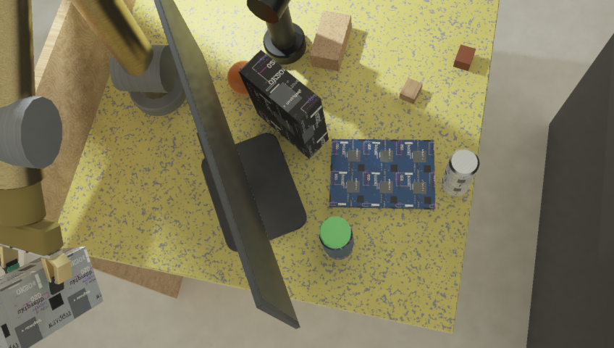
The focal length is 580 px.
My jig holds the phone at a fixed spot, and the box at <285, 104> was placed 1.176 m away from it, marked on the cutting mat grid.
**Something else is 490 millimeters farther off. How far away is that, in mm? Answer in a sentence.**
That would be 1666 millimeters.

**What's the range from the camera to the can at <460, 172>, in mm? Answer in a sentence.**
The camera is 1162 millimeters from the can at <460, 172>.

